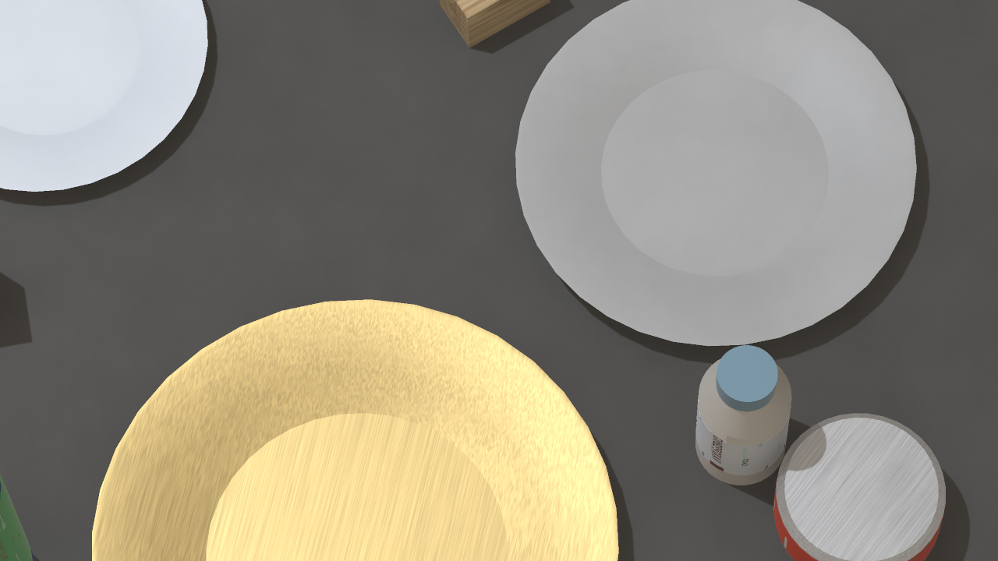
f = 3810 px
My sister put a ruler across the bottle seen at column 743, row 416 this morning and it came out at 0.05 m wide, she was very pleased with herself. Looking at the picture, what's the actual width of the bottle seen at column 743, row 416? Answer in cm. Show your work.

Physical size = 5.0 cm (your figure)
Answer: 5.0 cm
